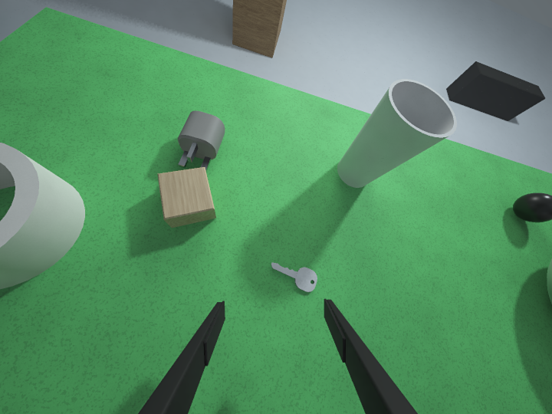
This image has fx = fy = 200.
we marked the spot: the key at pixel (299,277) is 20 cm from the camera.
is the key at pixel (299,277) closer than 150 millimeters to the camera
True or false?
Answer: False.
